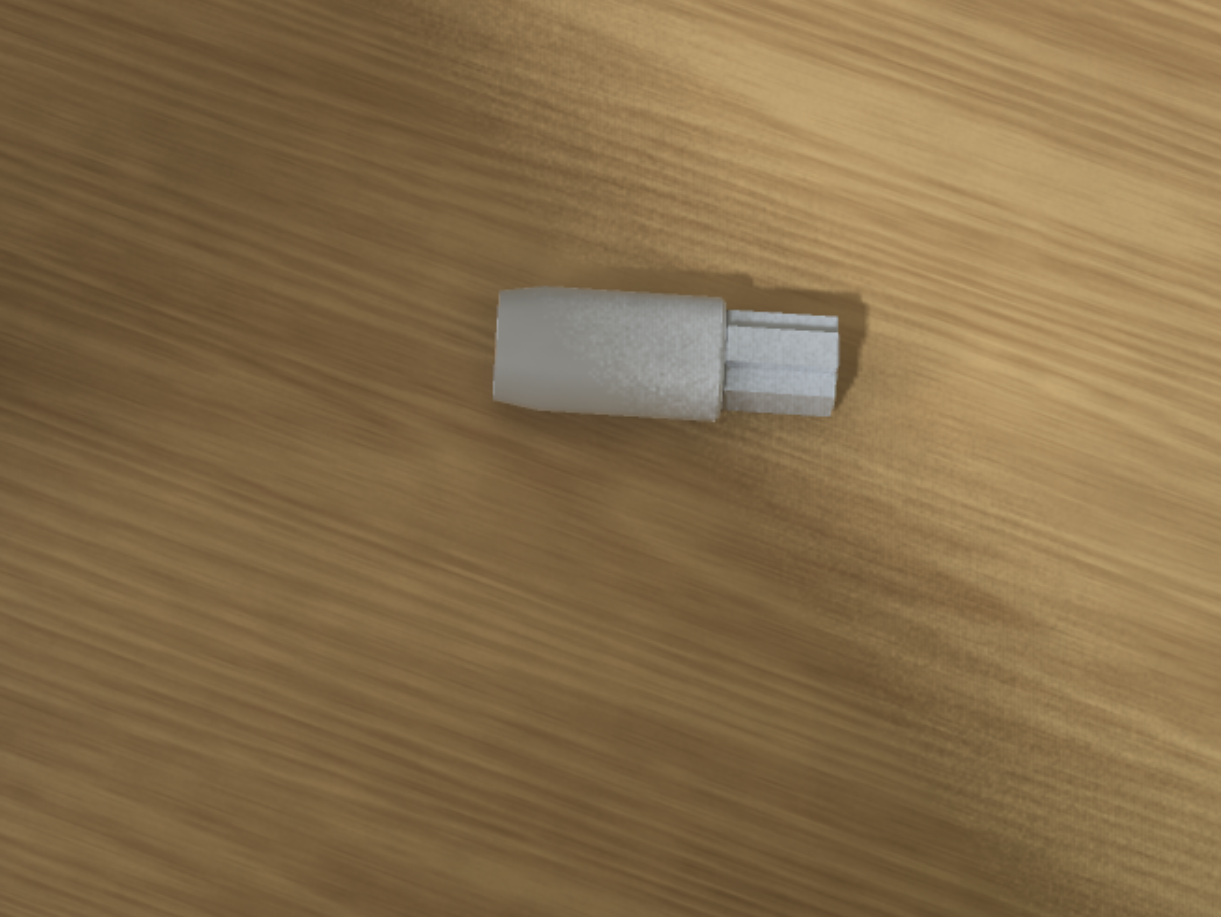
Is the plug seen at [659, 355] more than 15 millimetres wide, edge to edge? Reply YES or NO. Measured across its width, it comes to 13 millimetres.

NO

